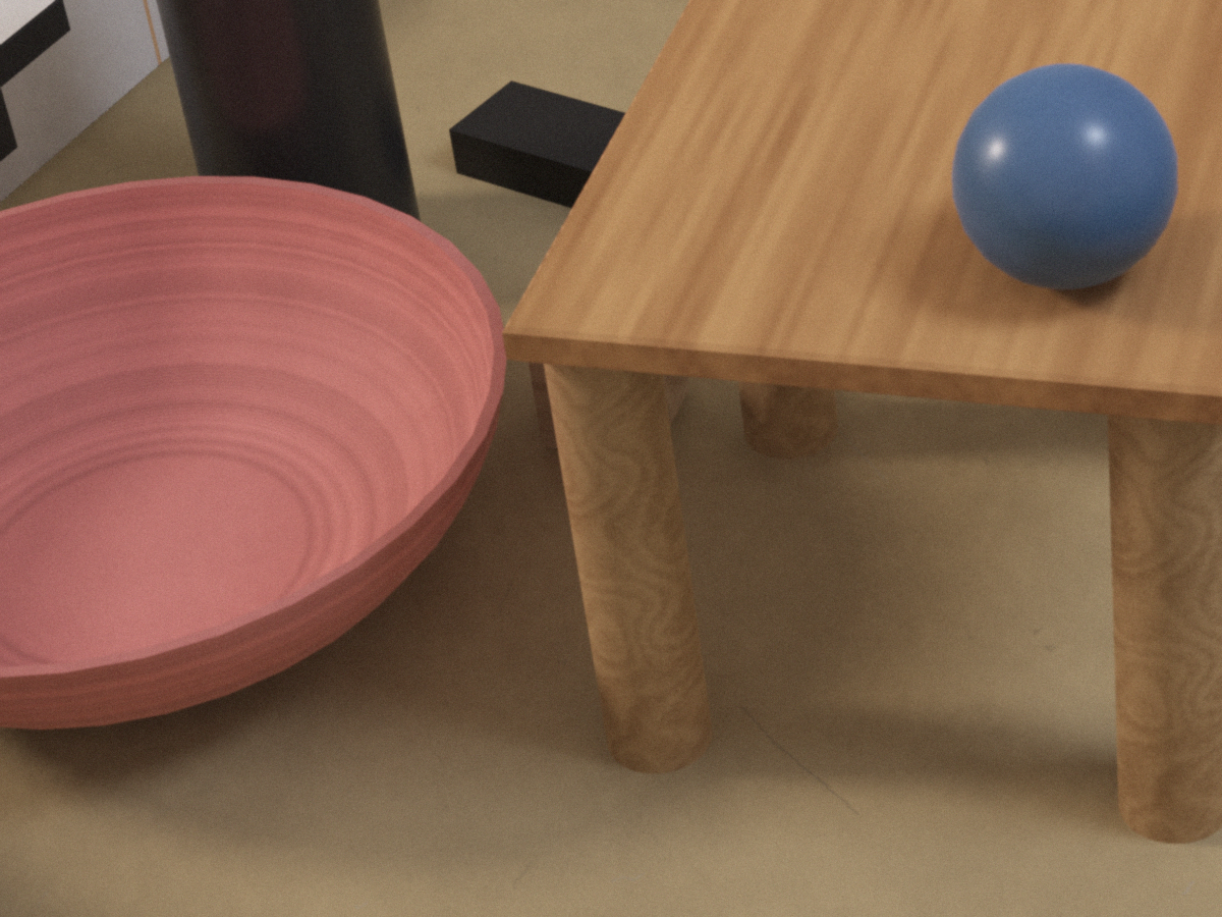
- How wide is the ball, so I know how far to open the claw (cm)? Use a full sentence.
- The width across the ball works out to 3.9cm.
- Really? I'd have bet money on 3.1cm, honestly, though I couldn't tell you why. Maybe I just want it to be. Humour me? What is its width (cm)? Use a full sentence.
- In reality, the ball is 3.9cm wide.
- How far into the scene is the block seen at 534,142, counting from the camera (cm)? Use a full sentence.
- In camera coordinates, the block seen at 534,142 has a depth of 80cm.
